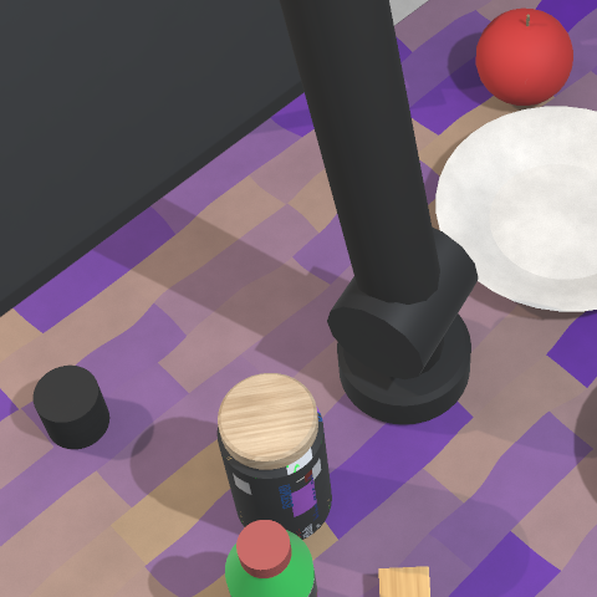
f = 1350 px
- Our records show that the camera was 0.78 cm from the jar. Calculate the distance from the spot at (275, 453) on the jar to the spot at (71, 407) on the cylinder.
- approximately 0.185 m
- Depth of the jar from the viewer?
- That 0.78 cm doesn't fit this picture. I'd estimate 0.779 m.
